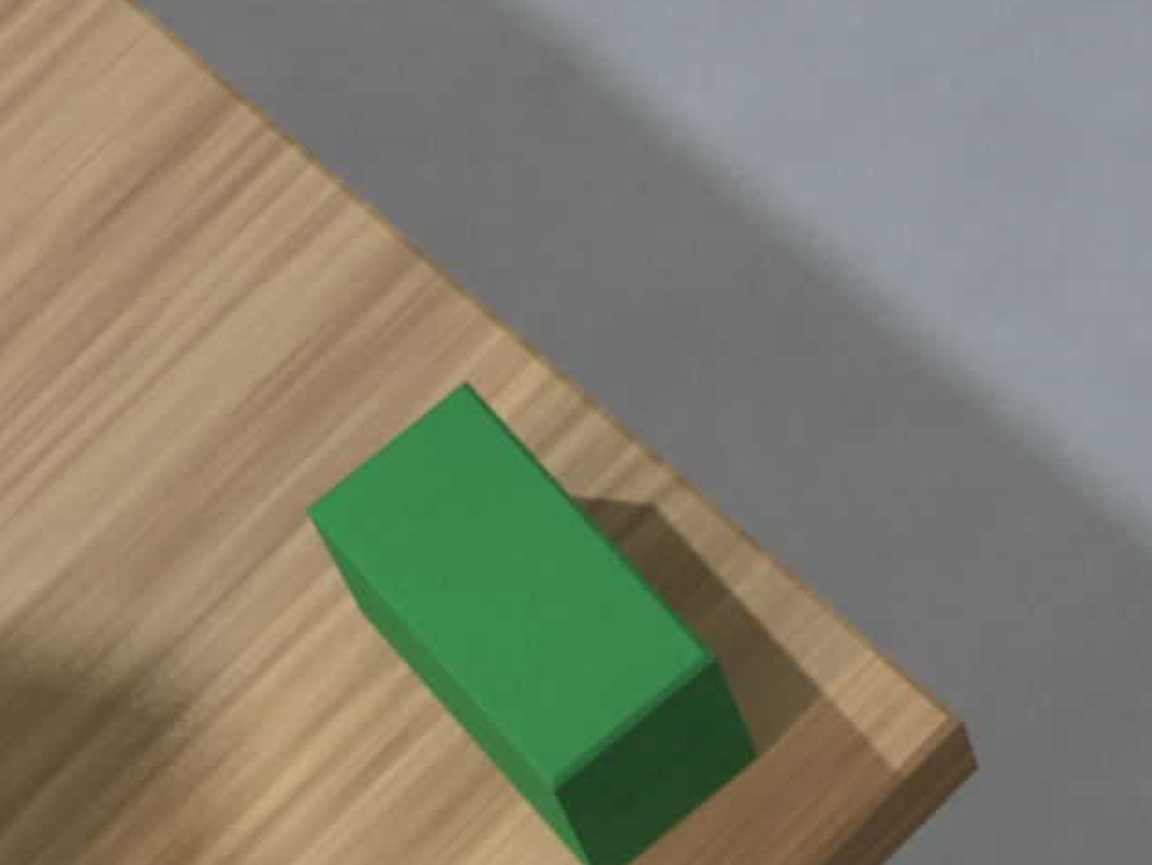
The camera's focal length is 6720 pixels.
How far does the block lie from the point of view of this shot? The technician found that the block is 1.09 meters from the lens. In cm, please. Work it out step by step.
Distance from the camera = 109.0 cm (your figure)
No estimate is needed, so the answer is 109.0 cm.
